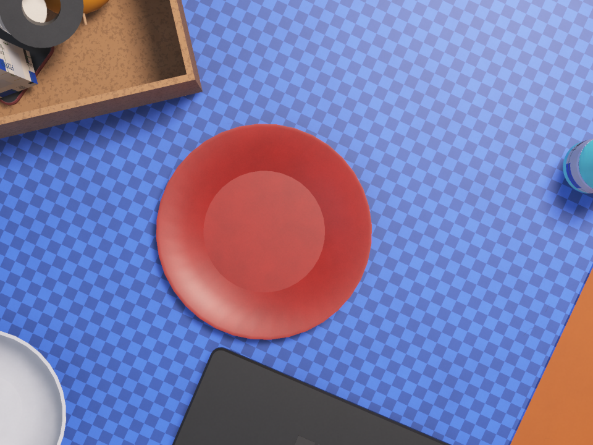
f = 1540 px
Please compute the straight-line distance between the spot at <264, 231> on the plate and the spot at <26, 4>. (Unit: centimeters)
28cm
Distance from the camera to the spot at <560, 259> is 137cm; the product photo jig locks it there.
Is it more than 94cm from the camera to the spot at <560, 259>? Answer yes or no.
Yes
